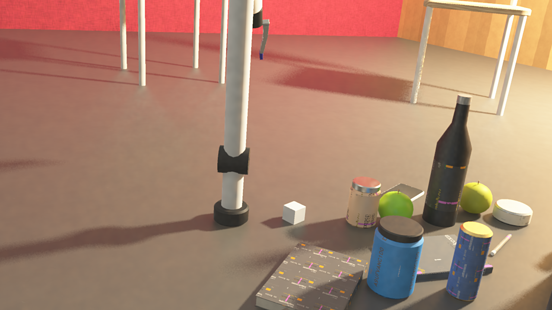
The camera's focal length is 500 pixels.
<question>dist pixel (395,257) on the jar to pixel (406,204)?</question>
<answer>Straight line: 11.3 inches.</answer>
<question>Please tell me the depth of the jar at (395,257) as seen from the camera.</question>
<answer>About 33 inches from the camera.</answer>
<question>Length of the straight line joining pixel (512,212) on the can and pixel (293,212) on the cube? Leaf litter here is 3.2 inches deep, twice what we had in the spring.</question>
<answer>Close to 20.5 inches.</answer>
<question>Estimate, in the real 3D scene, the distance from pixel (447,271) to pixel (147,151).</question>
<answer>35.2 inches or so.</answer>
